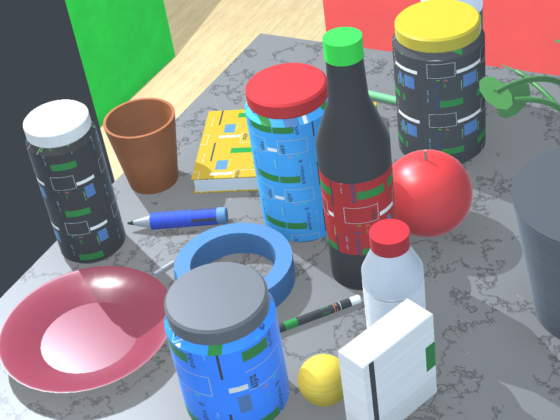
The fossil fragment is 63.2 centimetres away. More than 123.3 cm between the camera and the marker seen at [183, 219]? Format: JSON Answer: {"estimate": false}
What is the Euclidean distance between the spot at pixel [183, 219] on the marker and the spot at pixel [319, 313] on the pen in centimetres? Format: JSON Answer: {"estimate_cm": 18.7}
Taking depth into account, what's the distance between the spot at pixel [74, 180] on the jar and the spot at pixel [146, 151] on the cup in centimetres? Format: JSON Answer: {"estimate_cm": 11.5}
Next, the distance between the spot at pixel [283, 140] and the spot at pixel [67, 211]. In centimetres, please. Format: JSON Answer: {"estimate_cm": 20.7}
